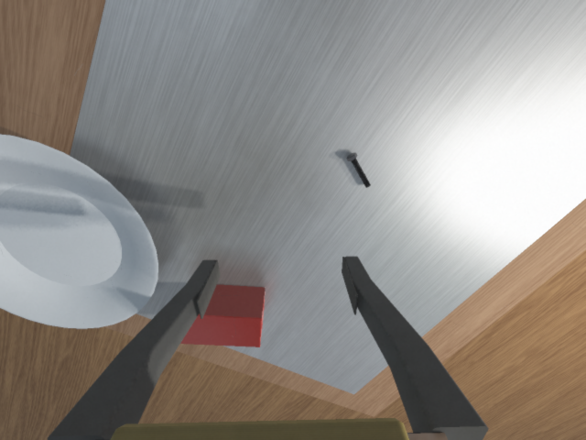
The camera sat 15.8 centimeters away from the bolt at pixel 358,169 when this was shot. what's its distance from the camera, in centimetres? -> It's 15.8 centimeters, as stated.
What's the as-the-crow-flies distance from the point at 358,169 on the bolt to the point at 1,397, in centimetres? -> 189.9 centimeters
